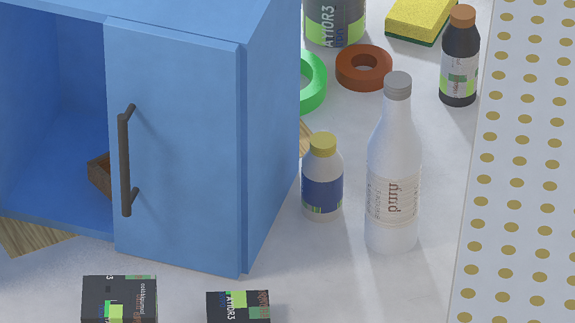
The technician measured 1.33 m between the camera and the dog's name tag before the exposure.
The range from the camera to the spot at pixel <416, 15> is 3.19 m.
